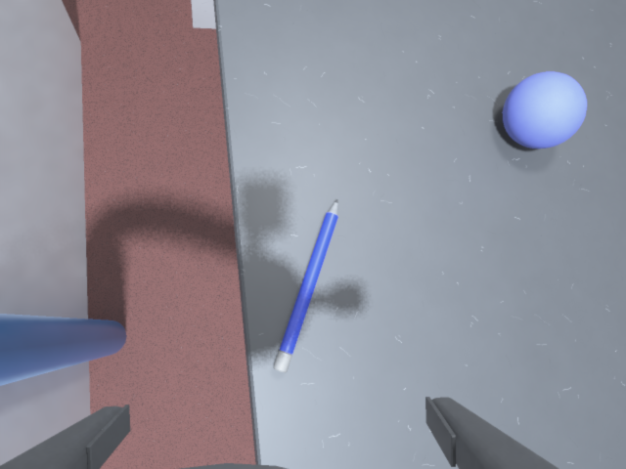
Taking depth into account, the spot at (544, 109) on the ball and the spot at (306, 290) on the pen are 24.9 centimeters apart.
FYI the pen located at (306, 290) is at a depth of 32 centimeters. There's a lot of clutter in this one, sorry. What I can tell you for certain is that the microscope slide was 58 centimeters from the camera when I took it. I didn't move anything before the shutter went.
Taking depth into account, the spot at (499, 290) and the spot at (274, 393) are 21 centimeters apart.
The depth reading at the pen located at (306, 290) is 32 centimeters.
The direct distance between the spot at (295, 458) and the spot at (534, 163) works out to 33.7 centimeters.
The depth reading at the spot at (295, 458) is 30.3 centimeters.
